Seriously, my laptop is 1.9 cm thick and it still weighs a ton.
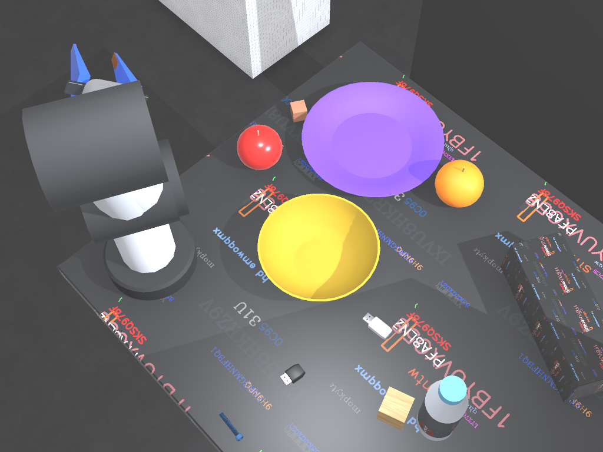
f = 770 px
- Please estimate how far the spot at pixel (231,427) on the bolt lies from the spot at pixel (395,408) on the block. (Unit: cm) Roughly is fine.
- 21 cm
